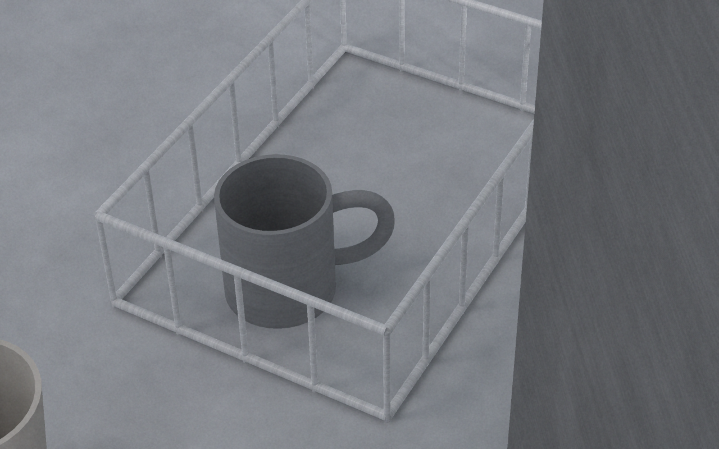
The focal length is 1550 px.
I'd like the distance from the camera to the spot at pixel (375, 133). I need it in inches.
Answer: 40.4 inches
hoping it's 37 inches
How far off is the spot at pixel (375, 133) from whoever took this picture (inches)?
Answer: 40.4 inches
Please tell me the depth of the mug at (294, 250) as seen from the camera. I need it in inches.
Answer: 33.9 inches
